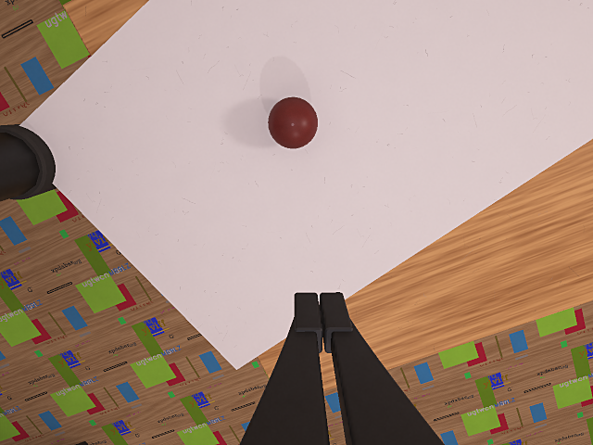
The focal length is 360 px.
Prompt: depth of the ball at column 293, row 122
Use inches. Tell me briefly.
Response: 14.9 inches.

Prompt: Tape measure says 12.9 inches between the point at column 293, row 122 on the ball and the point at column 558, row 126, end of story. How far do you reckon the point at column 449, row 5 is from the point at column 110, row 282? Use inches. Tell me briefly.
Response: I get 49 inches.

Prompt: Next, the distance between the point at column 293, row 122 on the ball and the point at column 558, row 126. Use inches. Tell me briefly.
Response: I get 12.9 inches.

